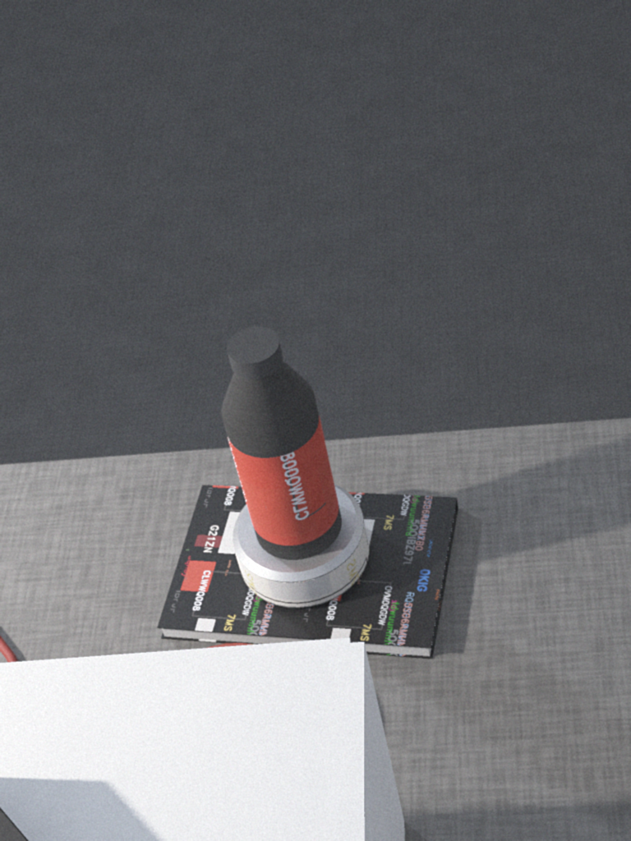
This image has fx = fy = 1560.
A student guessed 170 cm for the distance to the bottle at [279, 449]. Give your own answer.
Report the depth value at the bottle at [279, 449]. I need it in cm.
~90.2 cm
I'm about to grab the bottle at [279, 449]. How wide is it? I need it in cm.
~5.4 cm
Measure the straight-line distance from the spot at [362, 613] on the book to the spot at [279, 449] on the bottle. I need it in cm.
~14.1 cm
